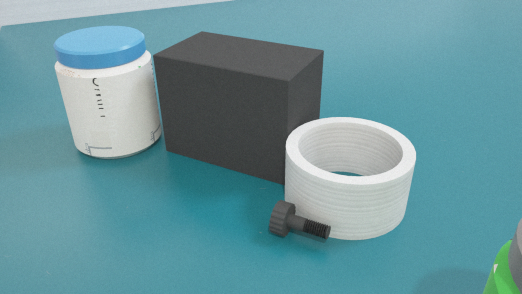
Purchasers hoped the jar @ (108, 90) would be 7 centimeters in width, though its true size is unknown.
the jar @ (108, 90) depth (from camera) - 37 centimeters
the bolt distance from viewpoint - 31 centimeters
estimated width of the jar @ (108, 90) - 8 centimeters
